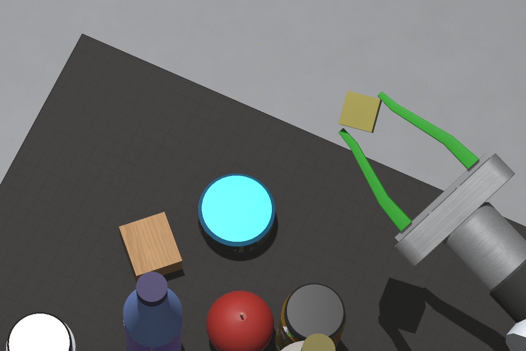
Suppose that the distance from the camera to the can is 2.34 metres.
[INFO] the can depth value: 2.34 metres
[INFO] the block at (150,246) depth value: 2.33 metres
